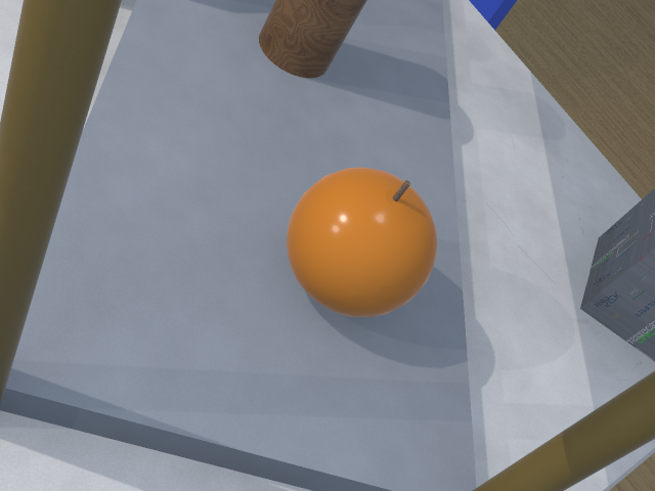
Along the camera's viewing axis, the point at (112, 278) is 30 cm out.
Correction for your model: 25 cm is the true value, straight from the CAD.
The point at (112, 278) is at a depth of 25 cm.
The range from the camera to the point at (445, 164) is 36.7 cm.
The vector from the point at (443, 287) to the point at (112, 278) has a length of 13.3 cm.
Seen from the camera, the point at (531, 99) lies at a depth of 47 cm.
